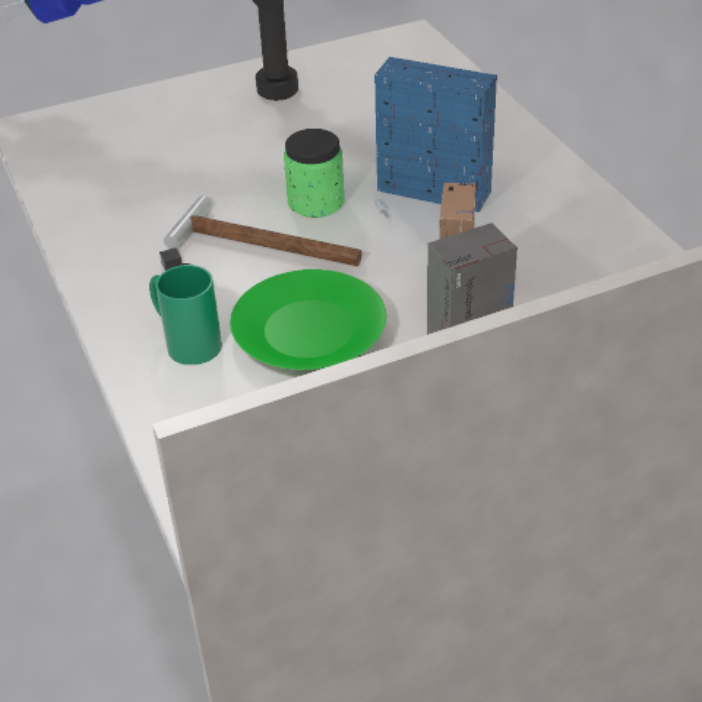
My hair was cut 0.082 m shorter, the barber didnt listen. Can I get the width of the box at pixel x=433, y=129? 0.18 m
